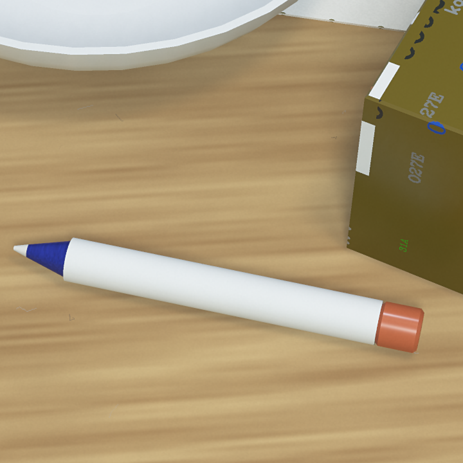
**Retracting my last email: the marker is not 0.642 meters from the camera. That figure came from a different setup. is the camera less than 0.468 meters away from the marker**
no

